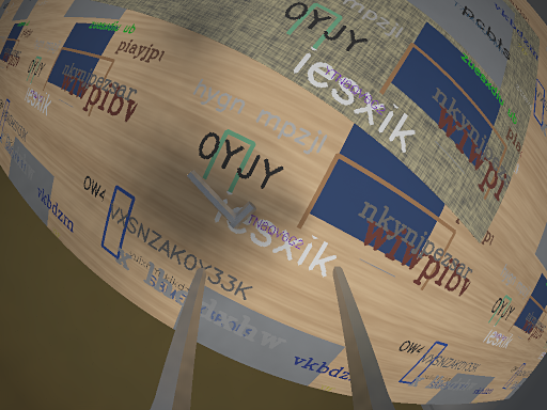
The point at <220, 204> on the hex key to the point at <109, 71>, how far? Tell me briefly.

Estimated: 14.7 centimeters.

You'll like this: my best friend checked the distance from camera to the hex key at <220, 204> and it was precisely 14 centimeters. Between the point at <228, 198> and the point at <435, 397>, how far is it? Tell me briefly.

It comes to 33.2 centimeters.

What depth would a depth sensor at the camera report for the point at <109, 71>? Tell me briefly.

It's 13.7 centimeters away.

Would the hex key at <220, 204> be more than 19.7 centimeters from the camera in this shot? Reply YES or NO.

NO

